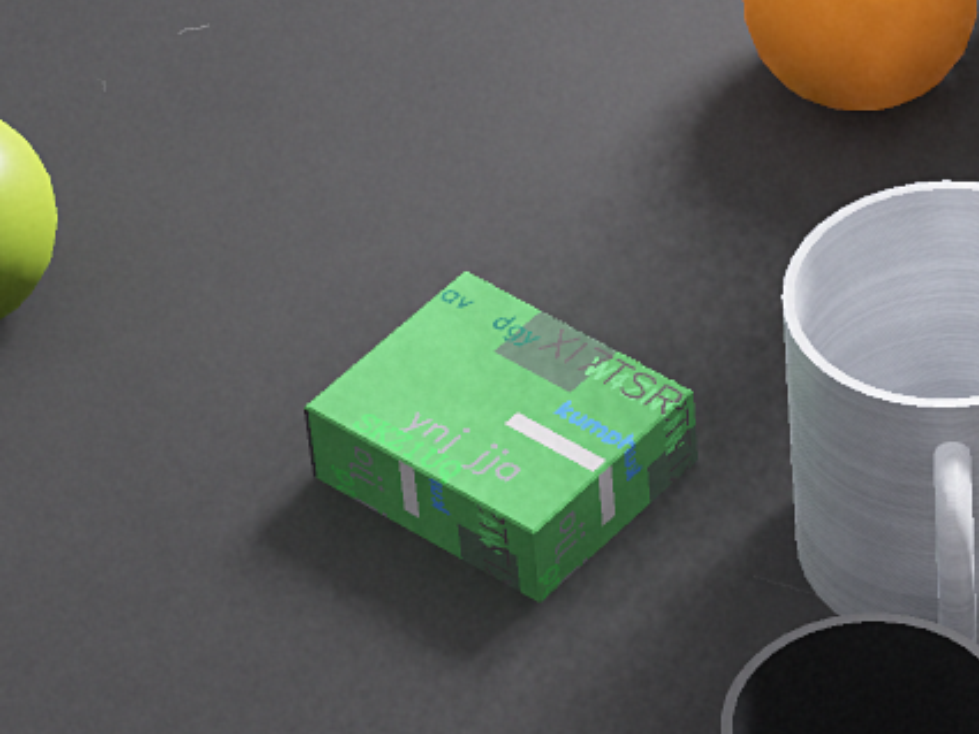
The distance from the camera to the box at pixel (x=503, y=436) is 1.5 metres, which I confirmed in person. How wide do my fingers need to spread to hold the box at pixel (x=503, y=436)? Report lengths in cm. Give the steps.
Distance from the camera = 150.0 cm (as stated)
Edge pixels: (365, 357), (639, 509)
Size in pixels = √((639 - 365)² + (509 - 357)²) = 313 px
Focal length ≈ 5960 px
Actual size = distance from the camera × size in pixels / focal length = 150.0 × 313 / 5960 = 7.9 cm
